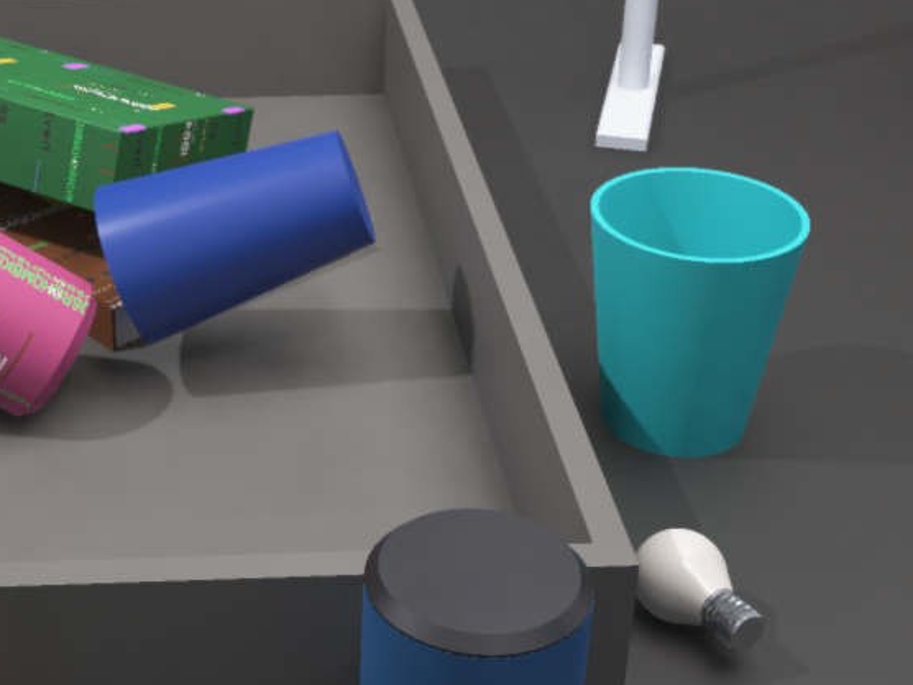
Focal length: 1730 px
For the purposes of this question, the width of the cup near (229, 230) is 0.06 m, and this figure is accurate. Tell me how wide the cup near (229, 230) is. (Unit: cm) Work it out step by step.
Actual size = 6.0 cm (your figure)
So the width is 6.0 cm.
